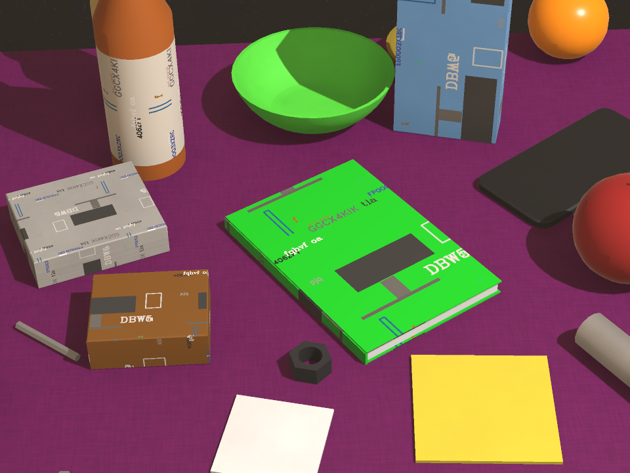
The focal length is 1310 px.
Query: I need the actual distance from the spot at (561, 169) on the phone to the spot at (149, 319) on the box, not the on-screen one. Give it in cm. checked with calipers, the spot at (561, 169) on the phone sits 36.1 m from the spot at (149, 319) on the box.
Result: That 36.1 m doesn't fit this picture. I'd estimate 36.1 cm.
